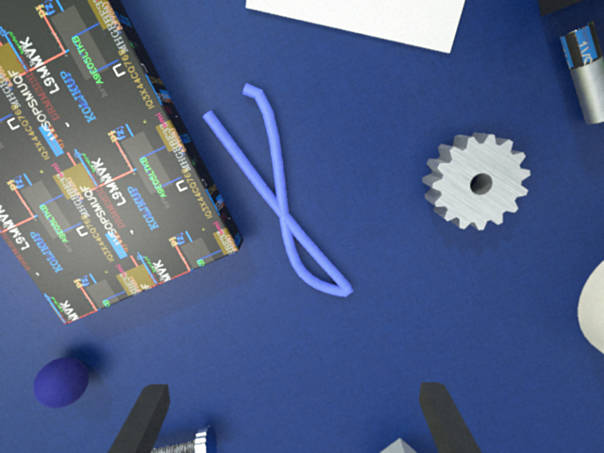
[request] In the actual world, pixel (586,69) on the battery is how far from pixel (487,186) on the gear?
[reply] 2.9 in.
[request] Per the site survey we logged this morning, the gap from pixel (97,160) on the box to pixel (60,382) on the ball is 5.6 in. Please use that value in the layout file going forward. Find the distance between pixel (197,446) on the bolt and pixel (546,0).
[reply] 13.2 in.
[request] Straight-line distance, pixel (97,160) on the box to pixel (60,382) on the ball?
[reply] 5.6 in.
